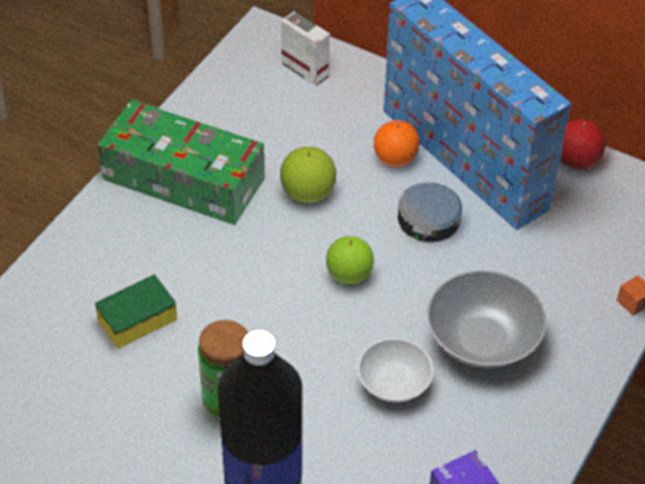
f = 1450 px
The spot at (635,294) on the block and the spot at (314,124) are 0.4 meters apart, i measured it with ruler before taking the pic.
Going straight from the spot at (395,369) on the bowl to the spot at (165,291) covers 0.2 meters.
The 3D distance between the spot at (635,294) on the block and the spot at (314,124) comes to 0.4 meters.
